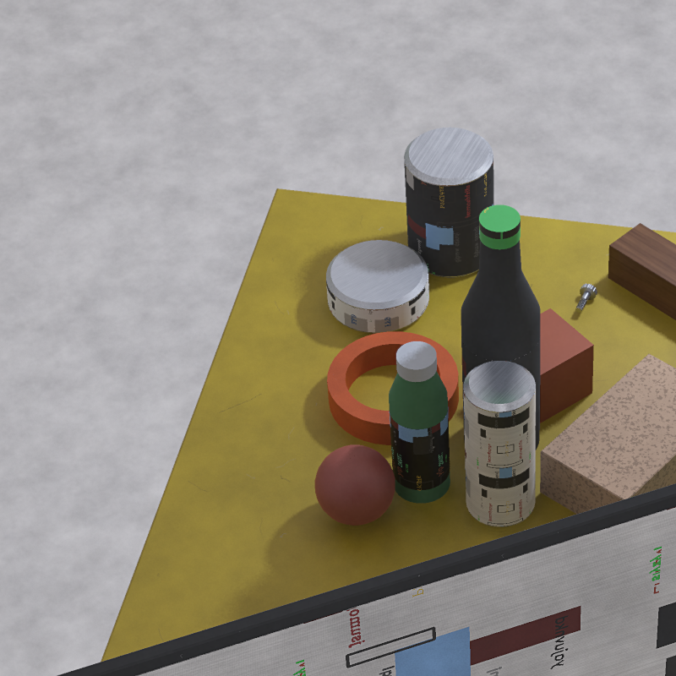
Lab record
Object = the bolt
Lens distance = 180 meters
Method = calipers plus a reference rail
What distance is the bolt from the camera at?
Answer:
About 2.02 meters, going by the photo. Is 180 meters a typo?
